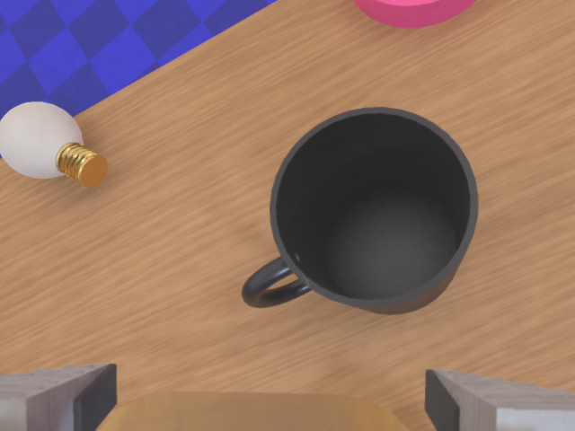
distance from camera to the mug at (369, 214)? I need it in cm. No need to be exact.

around 30 cm

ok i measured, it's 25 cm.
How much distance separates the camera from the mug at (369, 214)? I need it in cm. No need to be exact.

25 cm

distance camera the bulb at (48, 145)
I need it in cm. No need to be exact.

around 28 cm

